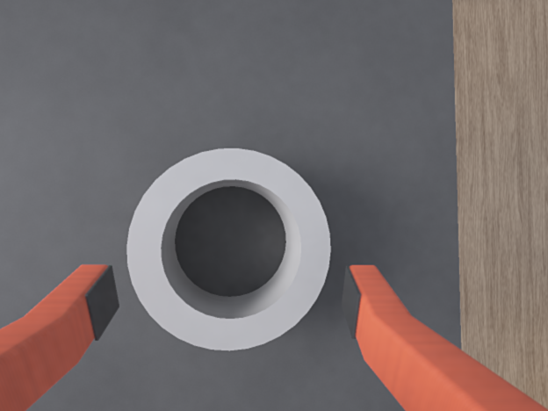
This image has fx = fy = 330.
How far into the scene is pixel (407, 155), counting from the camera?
around 24.8 cm
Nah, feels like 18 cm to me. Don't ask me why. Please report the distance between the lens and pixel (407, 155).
around 24.8 cm
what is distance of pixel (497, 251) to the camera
around 130.5 cm
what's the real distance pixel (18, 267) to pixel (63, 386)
around 8.1 cm
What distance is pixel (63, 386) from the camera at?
around 21.2 cm
